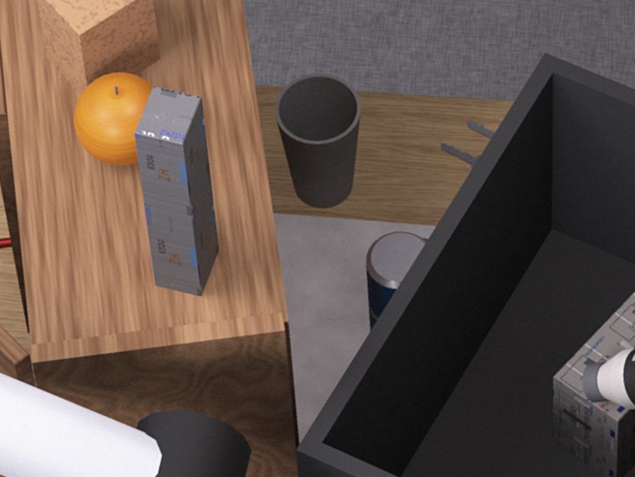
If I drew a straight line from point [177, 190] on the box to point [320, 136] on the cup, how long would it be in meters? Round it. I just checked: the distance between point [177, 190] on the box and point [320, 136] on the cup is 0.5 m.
0.5
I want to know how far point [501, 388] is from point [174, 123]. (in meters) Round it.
0.5
